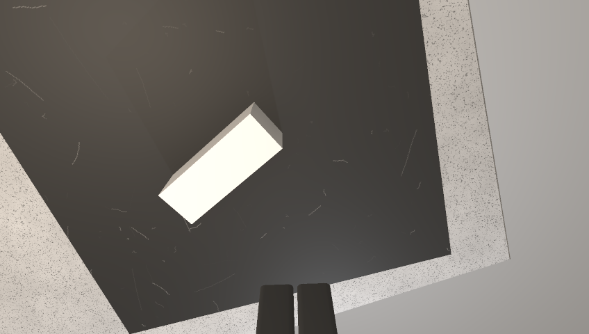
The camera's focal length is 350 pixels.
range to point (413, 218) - 35.2 cm
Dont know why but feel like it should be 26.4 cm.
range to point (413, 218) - 35.2 cm
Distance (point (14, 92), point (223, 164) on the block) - 18.8 cm
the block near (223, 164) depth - 27.7 cm
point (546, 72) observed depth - 111.6 cm
